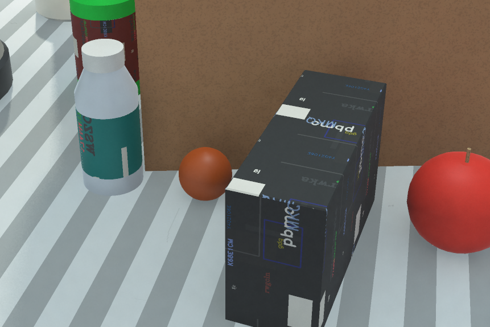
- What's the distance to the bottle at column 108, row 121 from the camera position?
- 60.5 cm.
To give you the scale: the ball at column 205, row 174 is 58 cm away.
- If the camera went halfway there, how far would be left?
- 29 cm.
